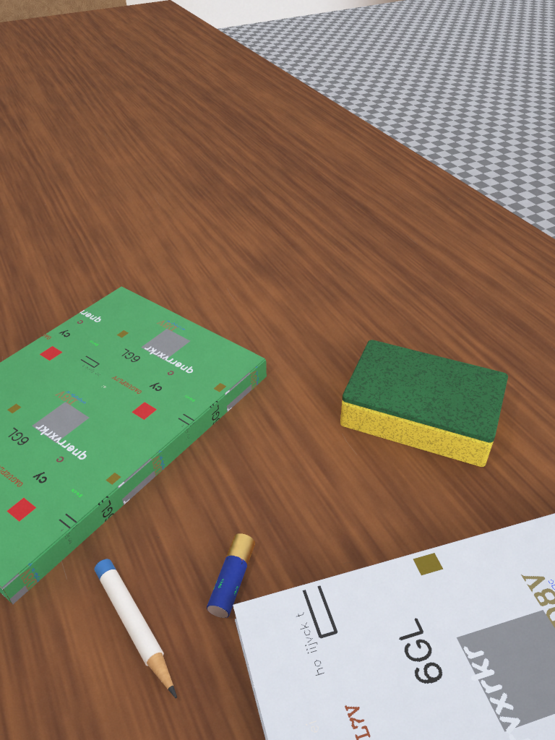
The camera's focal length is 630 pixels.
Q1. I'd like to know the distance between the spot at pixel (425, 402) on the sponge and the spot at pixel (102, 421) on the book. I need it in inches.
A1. 9.3 inches

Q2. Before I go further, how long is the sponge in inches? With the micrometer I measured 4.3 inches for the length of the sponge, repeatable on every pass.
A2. 4.3 inches

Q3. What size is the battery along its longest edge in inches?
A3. 2 inches

